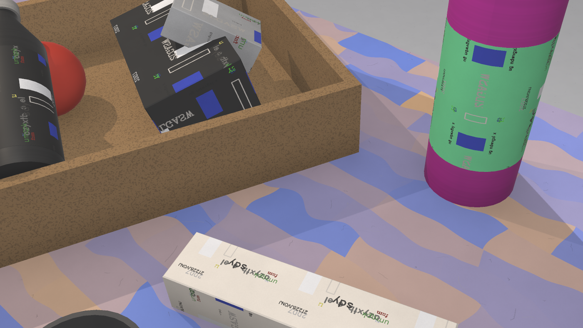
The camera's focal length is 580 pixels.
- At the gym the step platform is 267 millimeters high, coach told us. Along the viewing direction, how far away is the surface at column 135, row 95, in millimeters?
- 614 millimeters
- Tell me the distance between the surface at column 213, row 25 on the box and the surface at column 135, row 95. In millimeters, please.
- 143 millimeters
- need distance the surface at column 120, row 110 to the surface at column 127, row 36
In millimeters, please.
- 75 millimeters
